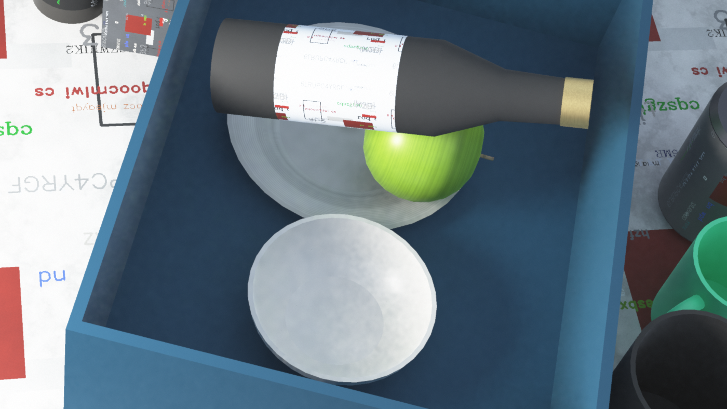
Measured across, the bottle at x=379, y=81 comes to 5.9 centimeters.
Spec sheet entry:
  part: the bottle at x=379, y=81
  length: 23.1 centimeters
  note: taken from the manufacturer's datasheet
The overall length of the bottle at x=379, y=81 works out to 23.1 centimeters.
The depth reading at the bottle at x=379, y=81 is 92.1 centimeters.
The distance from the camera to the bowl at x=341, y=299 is 99.1 centimeters.
